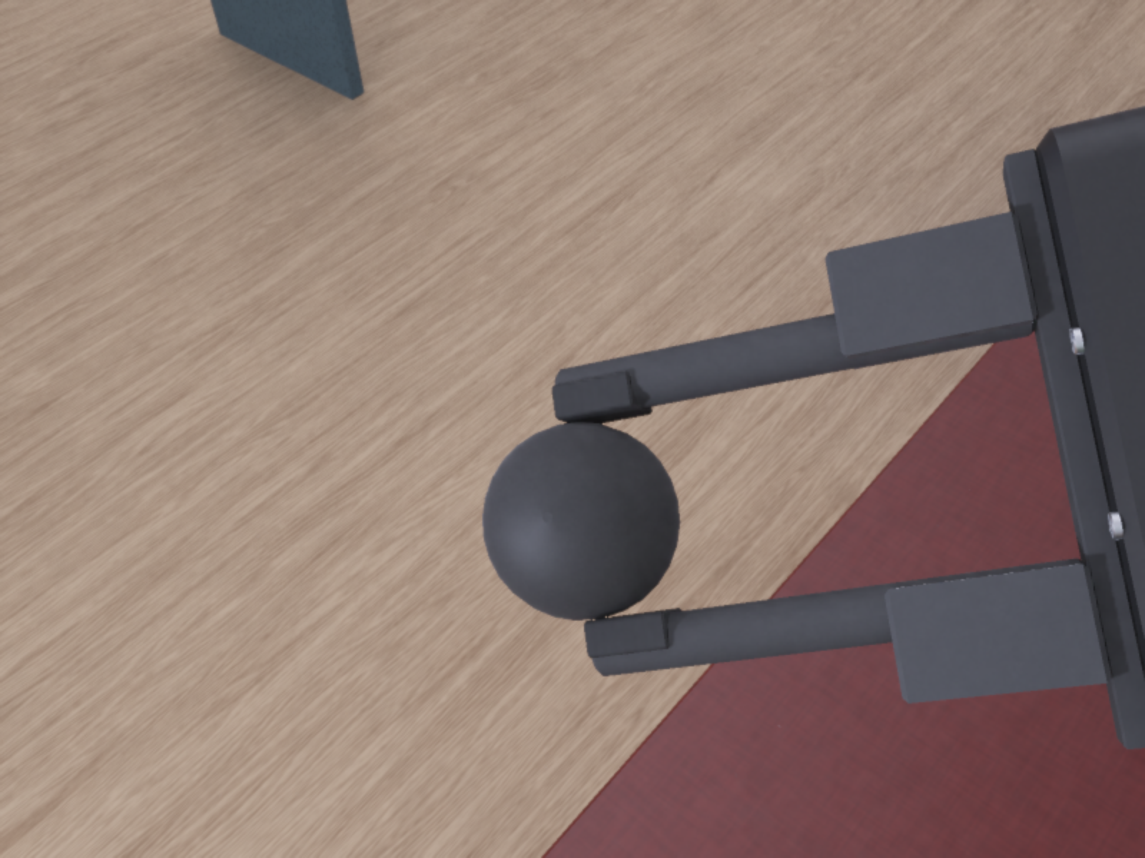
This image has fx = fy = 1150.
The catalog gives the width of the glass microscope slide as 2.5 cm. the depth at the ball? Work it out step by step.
Actual size ≈ 4.1 cm
Edge pixels: (483, 521), (679, 521)
Apparent size = 679 − 483 = 196 px
Depth = focal length × actual size / apparent size = 1150 × 4.1 / 196 = 24.1 cm
